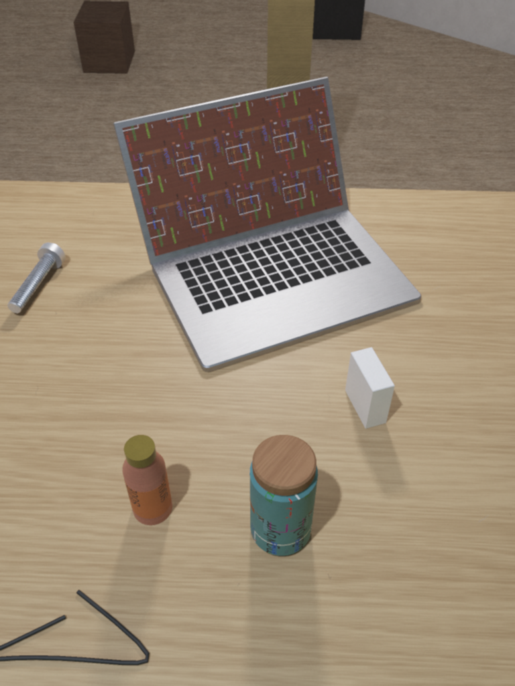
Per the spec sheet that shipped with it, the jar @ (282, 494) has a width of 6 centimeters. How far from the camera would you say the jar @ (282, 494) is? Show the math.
Real size: about 6.0 cm, as given
Edge pixels: (250, 495), (315, 495)
Size in pixels = 315 - 250 = 65 px
Focal length: about 690 px
Depth = focal length * real size / size in pixels = 690 * 6.0 / 65 = 63.7 cm
